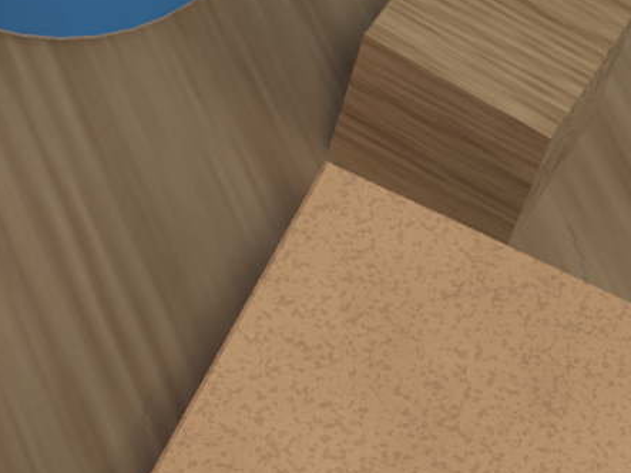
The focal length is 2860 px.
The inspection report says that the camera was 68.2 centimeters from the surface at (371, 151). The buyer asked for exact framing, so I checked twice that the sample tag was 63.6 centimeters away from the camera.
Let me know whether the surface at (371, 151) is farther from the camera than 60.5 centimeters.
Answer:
yep
